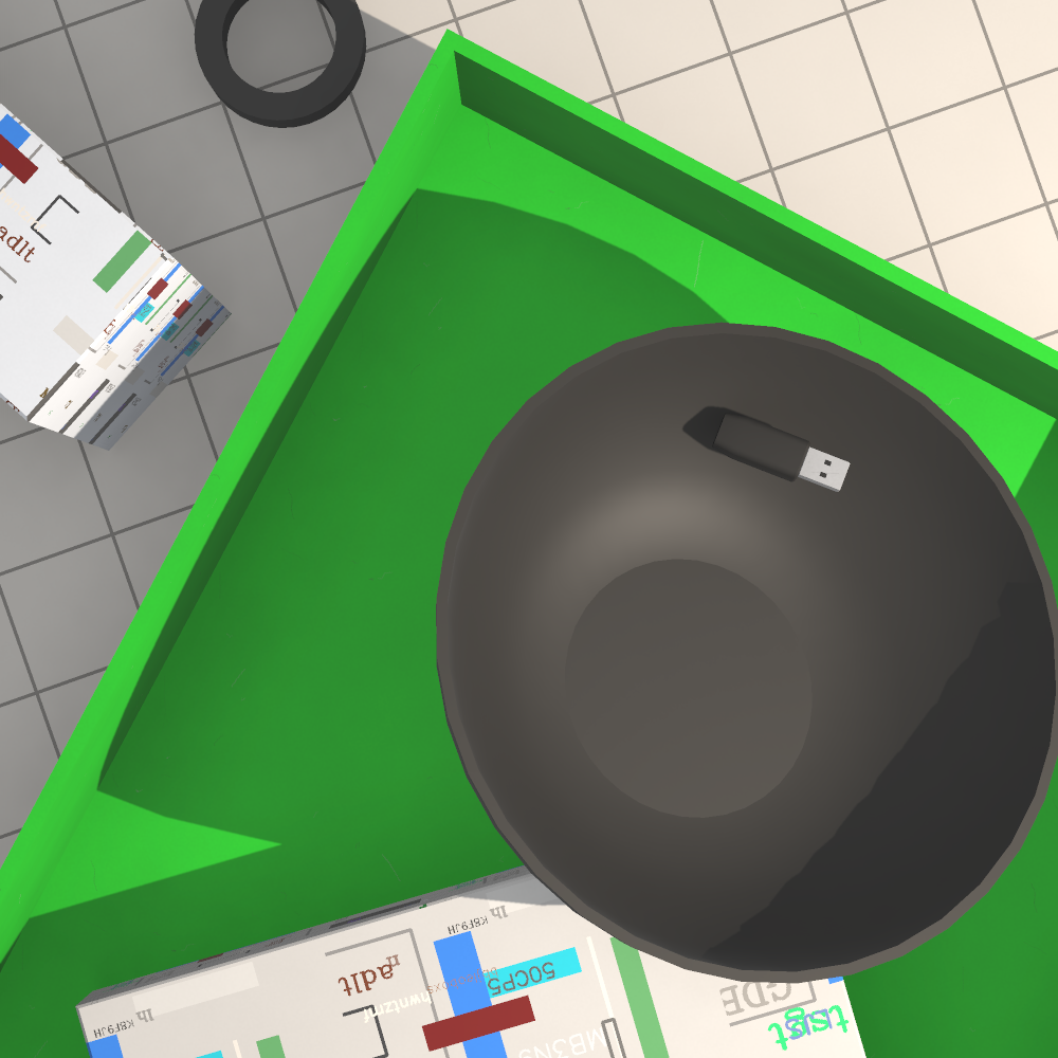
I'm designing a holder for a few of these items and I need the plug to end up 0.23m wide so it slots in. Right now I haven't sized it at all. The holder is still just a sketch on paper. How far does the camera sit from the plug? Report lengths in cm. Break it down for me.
Real size ≈ 1.2 cm
Opposite edges: (773, 474), (788, 434)
Apparent size = √((788 − 773)² + (474 − 434)²) = 43 px
Focal length ≈ 4210 px
Distance from the camera = focal length × real size ÷ apparent size = 4210 × 1.2 ÷ 43 = 117.5 cm
